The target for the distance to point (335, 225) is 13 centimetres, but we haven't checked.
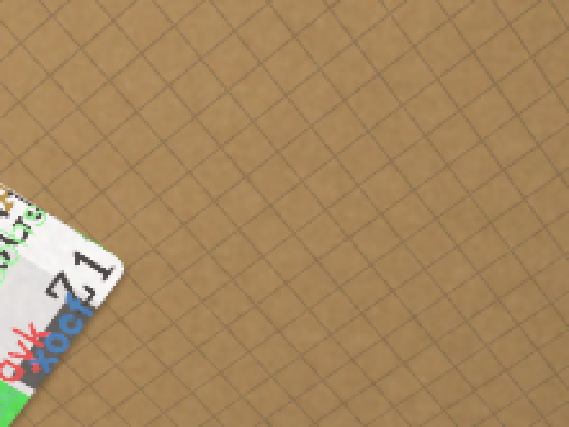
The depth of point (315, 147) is 20.1 centimetres.
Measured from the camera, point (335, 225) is 20.8 centimetres away.
